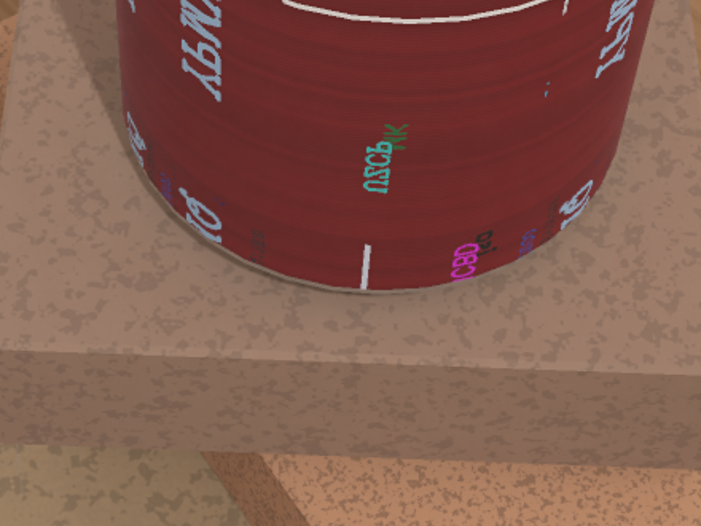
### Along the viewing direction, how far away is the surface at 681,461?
0.259 meters

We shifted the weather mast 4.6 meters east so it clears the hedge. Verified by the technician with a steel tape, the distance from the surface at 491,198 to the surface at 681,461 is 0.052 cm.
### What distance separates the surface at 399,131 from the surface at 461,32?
0.017 meters

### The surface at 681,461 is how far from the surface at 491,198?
About 0.052 meters, going by the photo. Is 0.052 cm a typo?

